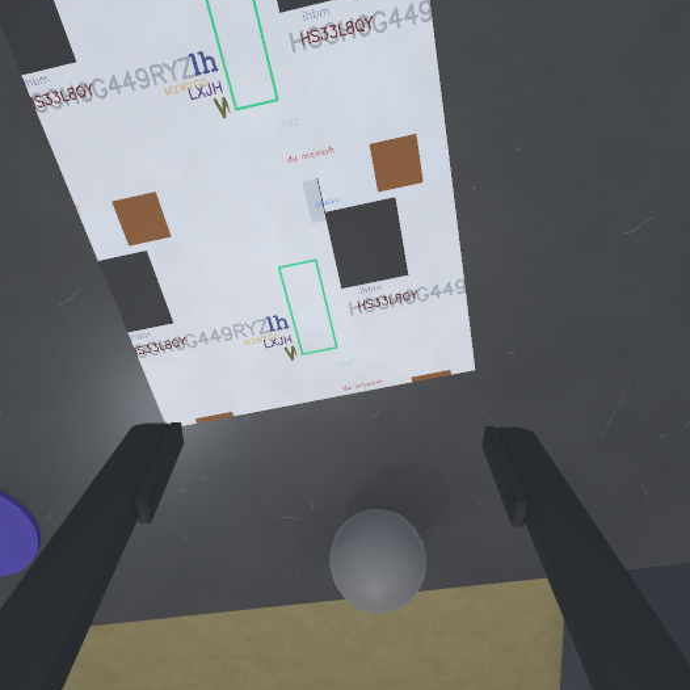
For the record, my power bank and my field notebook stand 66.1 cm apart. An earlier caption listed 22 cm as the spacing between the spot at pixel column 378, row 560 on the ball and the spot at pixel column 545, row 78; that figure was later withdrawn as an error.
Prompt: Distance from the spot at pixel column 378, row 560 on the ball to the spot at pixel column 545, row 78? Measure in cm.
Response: roughly 29.6 centimetres

